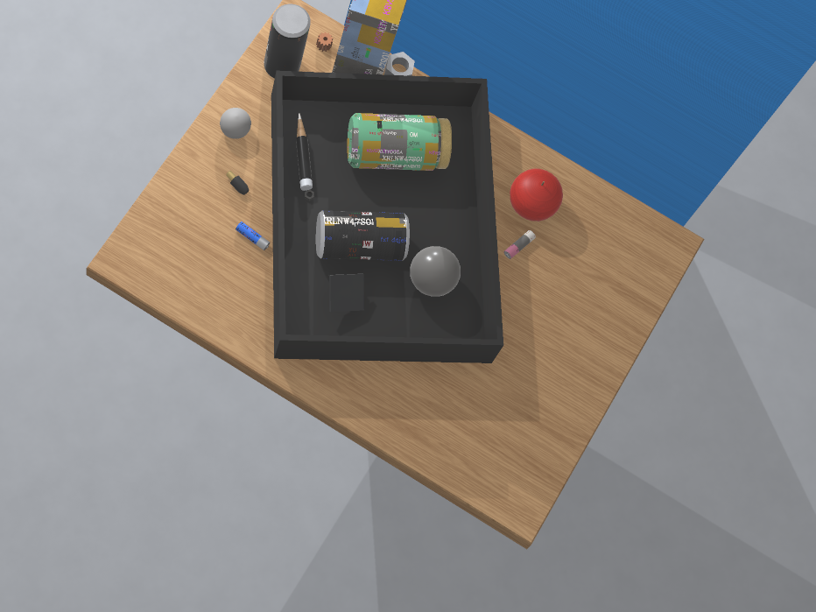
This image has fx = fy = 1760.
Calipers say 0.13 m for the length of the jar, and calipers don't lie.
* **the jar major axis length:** 0.13 m
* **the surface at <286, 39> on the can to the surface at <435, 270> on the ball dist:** 0.34 m
